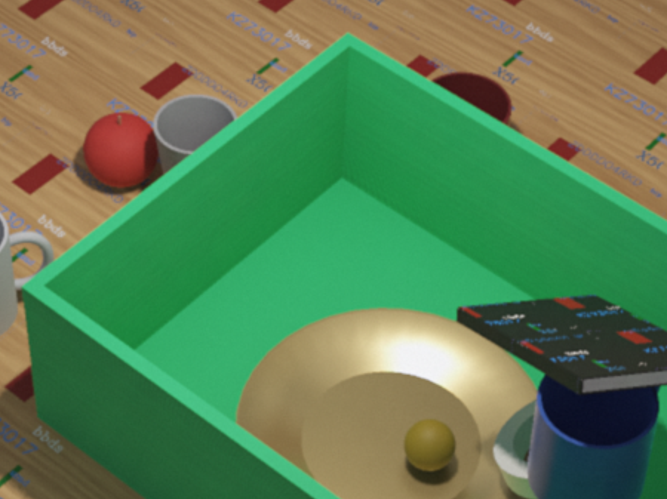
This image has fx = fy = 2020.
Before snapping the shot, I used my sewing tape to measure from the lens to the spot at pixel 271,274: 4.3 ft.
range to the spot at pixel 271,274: 4.3 ft
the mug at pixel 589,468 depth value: 3.5 ft
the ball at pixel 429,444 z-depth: 3.9 ft
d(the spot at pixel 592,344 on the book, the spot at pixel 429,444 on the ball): 0.5 ft
